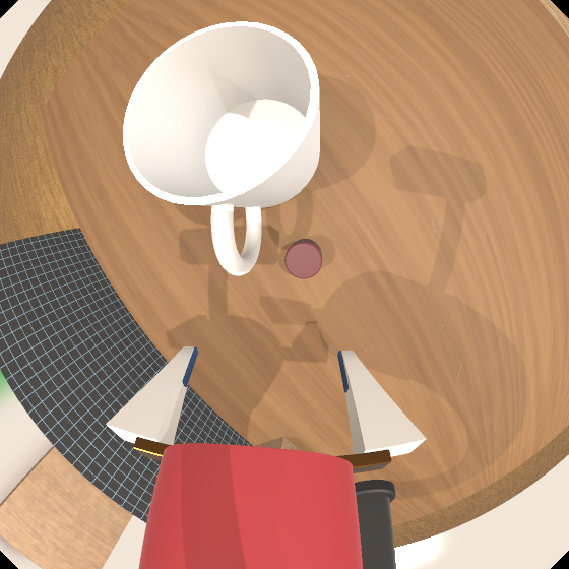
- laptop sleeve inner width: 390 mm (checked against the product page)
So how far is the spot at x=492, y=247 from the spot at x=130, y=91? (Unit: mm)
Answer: 358
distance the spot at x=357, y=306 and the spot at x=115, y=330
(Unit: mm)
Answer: 580
